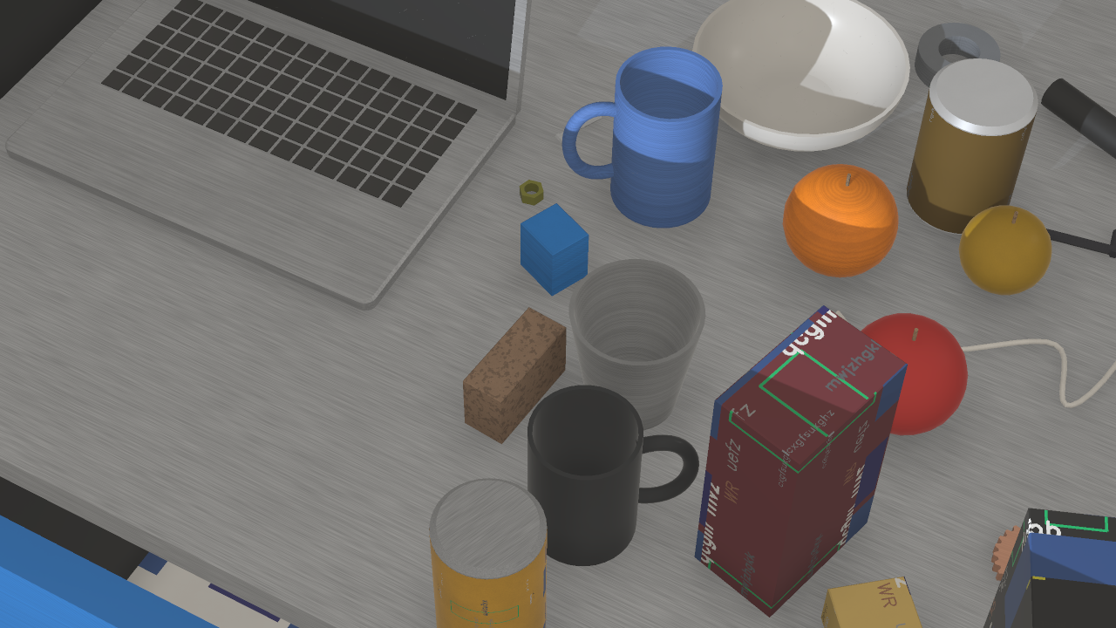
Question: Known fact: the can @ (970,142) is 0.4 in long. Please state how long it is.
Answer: Roughly 0.4ft. The 0.4 in figure must have the wrong number or unit.

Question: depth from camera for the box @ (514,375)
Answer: 4ft

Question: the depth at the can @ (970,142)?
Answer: 4.2ft

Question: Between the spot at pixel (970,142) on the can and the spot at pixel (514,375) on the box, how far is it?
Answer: 1.2ft

